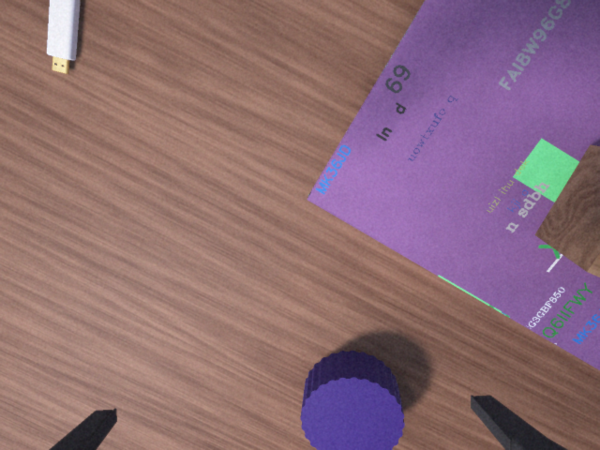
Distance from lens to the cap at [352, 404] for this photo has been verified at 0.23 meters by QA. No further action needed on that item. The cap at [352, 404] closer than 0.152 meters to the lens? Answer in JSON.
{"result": false}
